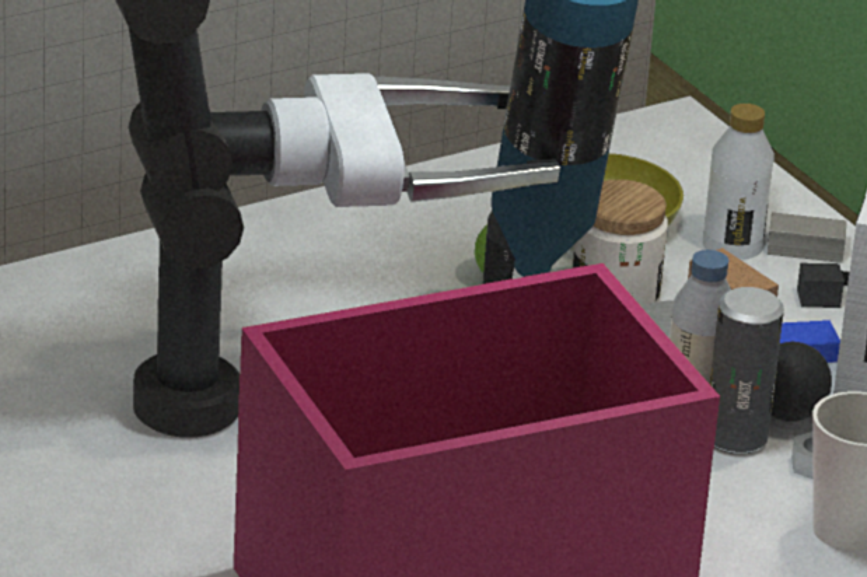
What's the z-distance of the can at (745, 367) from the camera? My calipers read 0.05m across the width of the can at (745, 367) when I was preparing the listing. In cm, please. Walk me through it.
Actual span = 5.0 cm (your figure)
Opposite edges: (712, 366), (774, 374)
Span in the image = √((774 - 712)² + (374 - 366)²) = 63 px
Focal length ≈ 4080 px
Distance = focal length · actual span / span in the image = 4080 · 5.0 / 63 = 323.8 cm
